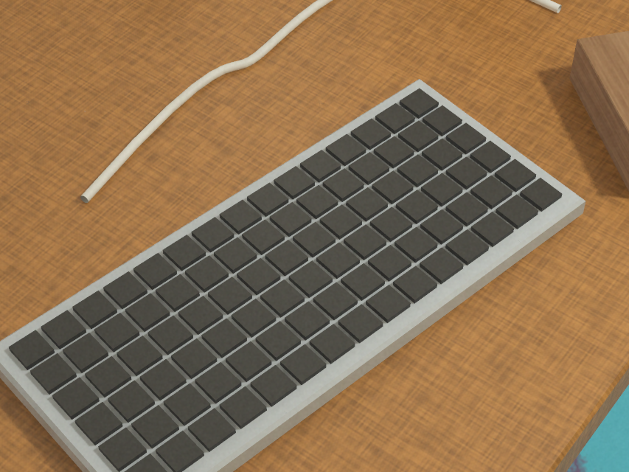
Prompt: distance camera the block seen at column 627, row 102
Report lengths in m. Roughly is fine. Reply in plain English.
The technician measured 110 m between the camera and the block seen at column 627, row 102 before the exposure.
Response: About 0.76 m, going by the photo. Is 110 m a typo?

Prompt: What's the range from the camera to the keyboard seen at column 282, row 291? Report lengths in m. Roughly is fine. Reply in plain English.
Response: Looks like 0.69 m.

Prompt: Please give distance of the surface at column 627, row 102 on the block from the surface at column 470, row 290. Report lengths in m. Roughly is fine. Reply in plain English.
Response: About 0.15 m.

